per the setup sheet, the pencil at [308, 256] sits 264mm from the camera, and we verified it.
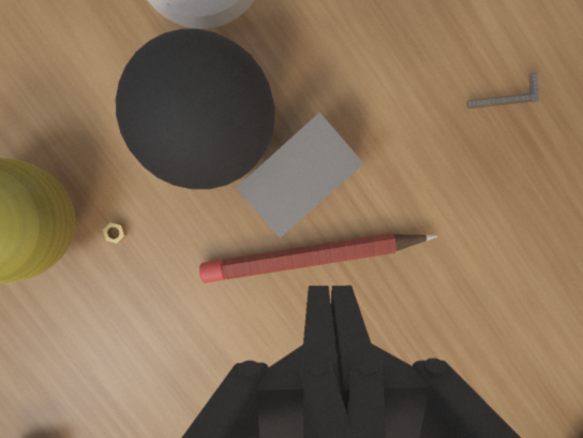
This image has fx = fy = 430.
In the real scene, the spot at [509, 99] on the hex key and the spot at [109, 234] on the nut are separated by 261mm, point to point.
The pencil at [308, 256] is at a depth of 264mm.
